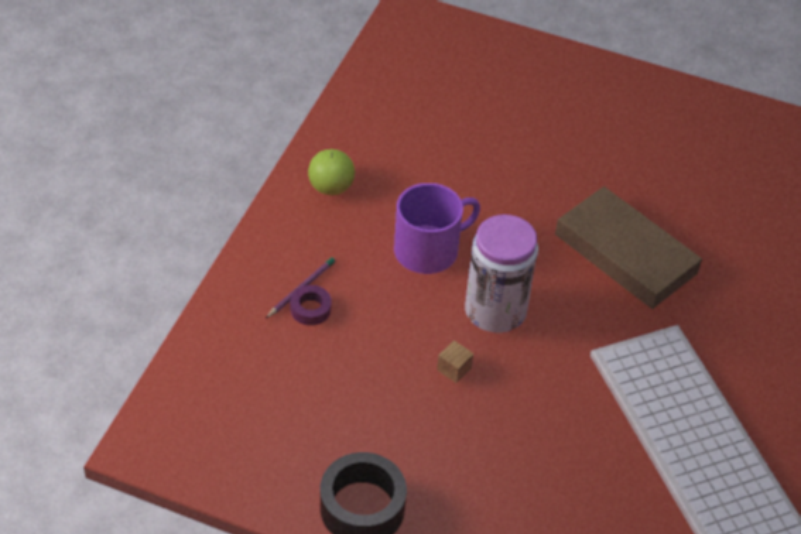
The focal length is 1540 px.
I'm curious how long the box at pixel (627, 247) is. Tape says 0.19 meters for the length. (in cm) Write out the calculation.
Real size = 19.0 cm (your figure)
There's nothing to calculate: the length is 19.0 cm.
